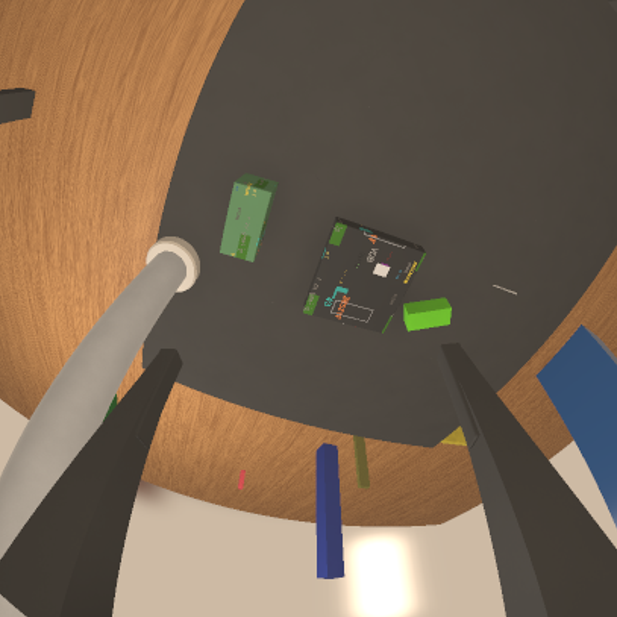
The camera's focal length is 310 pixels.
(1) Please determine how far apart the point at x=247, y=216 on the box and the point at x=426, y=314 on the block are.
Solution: approx. 30.8 centimetres
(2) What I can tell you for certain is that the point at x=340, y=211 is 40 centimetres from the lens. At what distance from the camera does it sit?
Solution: 40 centimetres
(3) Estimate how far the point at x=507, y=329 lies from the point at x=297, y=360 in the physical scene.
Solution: approx. 41.2 centimetres
